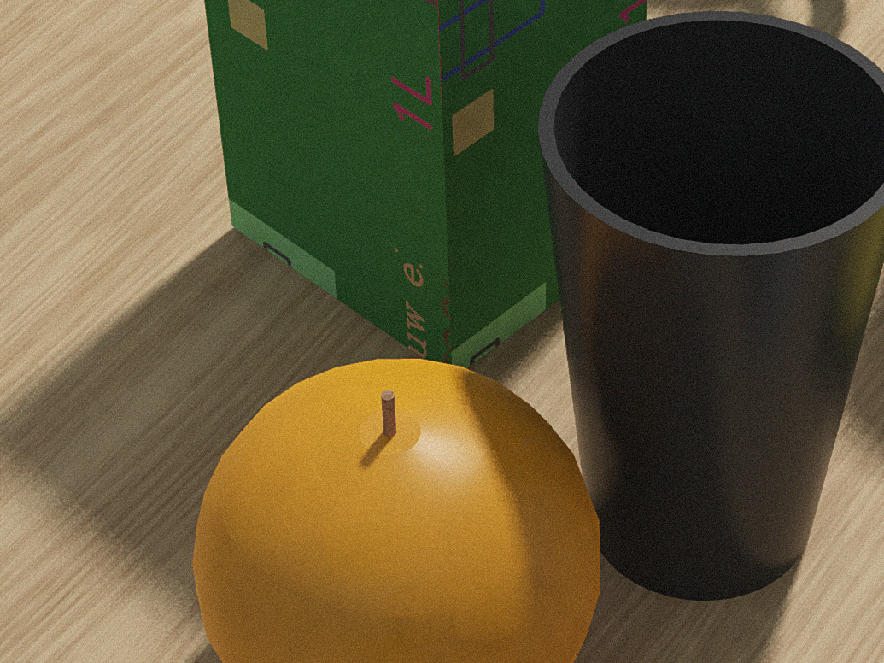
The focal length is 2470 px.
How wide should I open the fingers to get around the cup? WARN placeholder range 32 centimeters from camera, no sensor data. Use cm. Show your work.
Distance from the camera ≈ 48.6 cm
Edge pixels: (554, 261), (861, 344)
Apparent size = √((861 - 554)² + (344 - 261)²) = 318 px
Real size = distance from the camera · apparent size / focal length = 48.6 · 318 / 2470 = 6.3 cm
